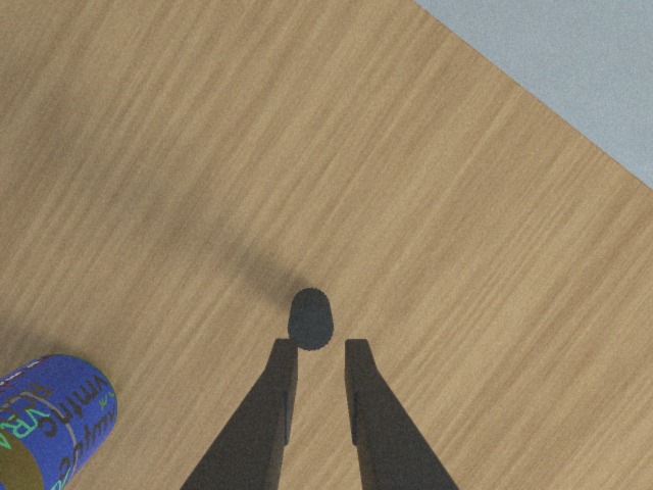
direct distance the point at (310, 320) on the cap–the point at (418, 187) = 8.2 cm
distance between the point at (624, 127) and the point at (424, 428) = 52.4 cm
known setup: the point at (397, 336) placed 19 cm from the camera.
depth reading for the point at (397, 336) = 19 cm
